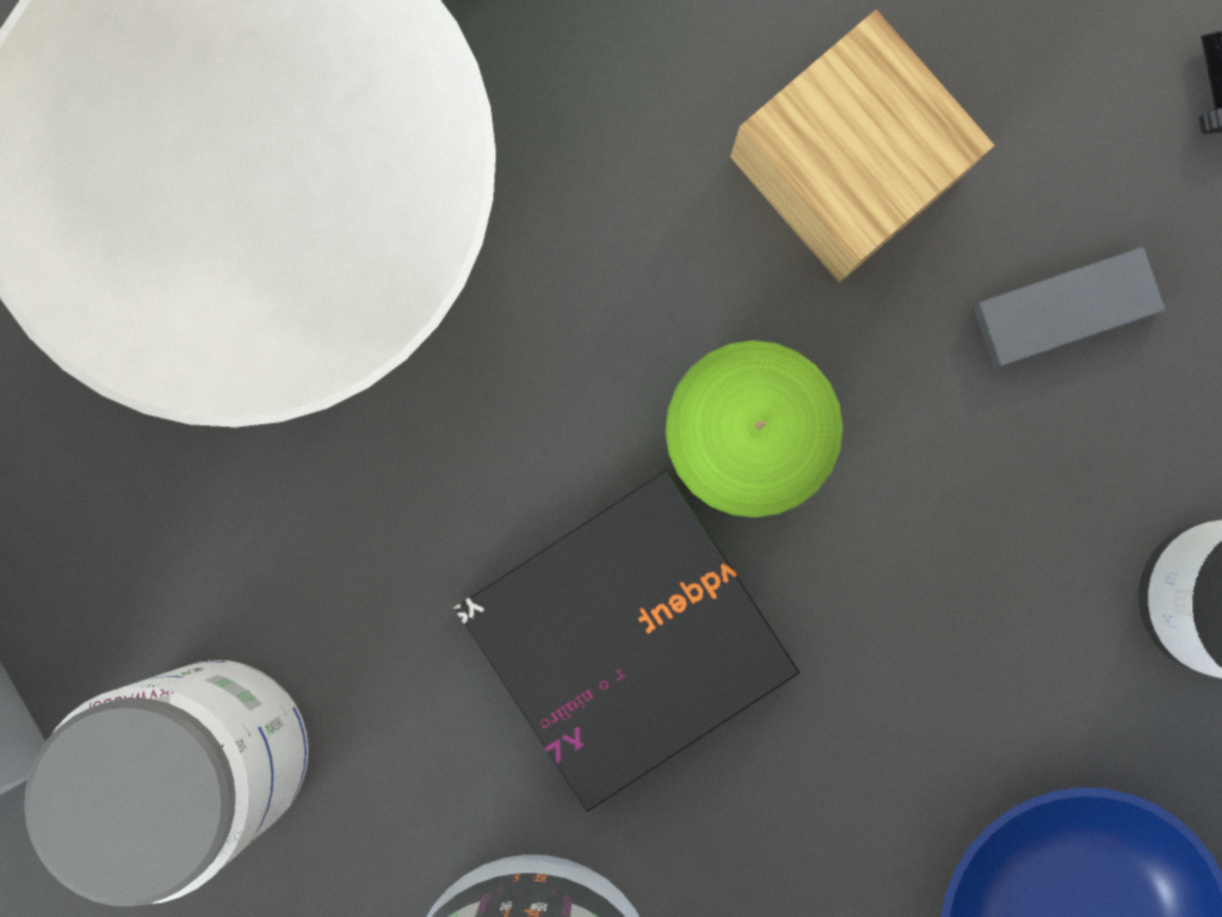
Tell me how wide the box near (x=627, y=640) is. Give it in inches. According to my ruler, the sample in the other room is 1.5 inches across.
That'd be about 3.5 inches.
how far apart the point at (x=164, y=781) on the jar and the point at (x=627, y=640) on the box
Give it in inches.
approx 7.3 inches
